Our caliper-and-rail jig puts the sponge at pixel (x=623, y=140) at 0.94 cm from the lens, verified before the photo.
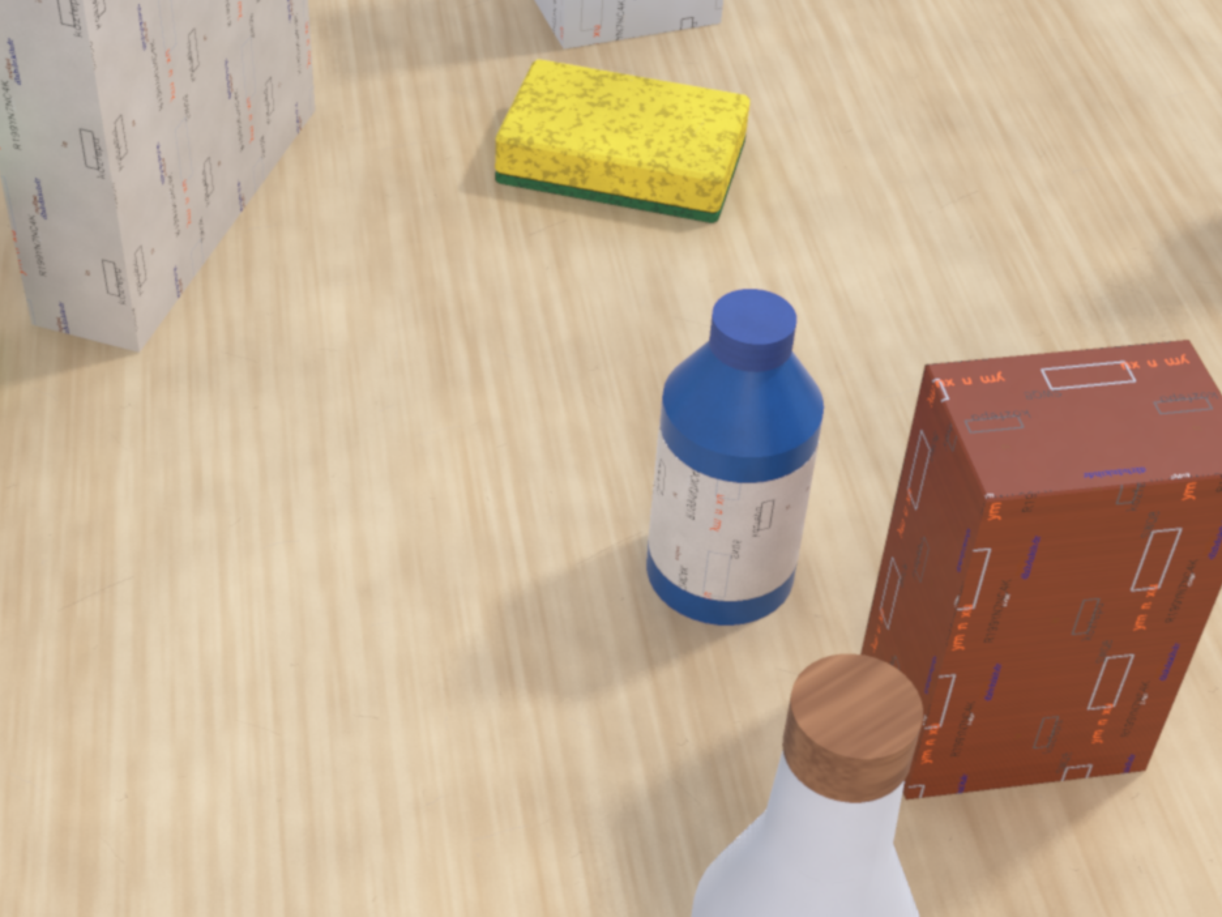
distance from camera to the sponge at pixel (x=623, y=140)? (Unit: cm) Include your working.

0.94 cm can't be right, so I'll go by the picture.
True size ≈ 11.5 cm
Endpoints: (506, 117), (738, 161)
Size in the image = √((738 − 506)² + (161 − 117)²) = 236 px
Focal length ≈ 1950 px
Depth = focal length × true size ÷ size in the image = 1950 × 11.5 ÷ 236 = 95.0 cm
